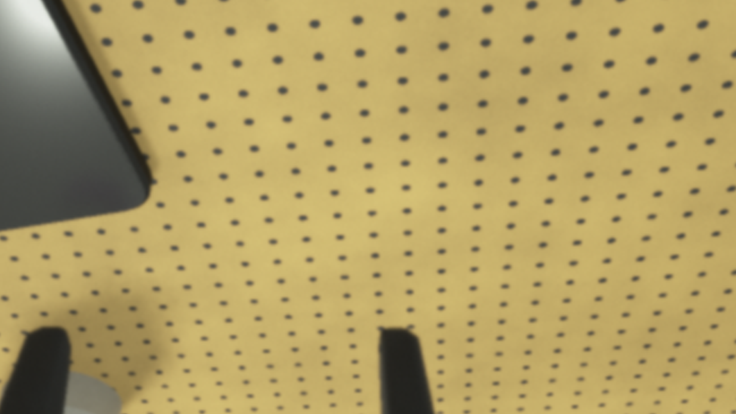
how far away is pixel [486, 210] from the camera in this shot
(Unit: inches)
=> 11.9 in
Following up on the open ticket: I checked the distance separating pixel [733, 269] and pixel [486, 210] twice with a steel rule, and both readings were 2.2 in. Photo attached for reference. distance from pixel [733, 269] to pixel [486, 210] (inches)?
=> 2.2 in
